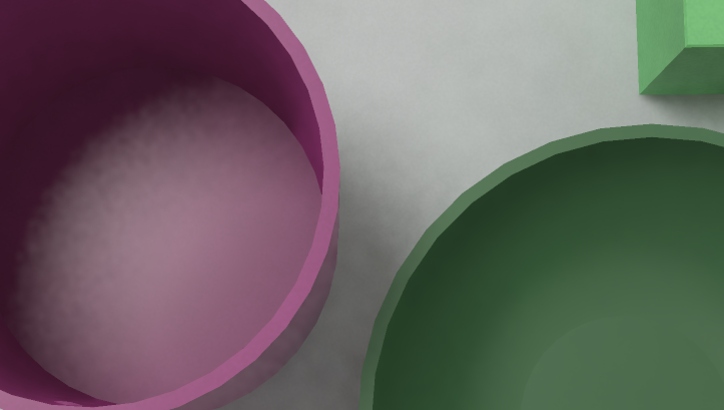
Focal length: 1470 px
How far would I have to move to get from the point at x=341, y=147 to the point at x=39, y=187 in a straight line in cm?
7.6 cm
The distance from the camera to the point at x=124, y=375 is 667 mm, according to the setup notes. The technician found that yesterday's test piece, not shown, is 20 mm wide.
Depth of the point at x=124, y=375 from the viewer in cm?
66.7 cm
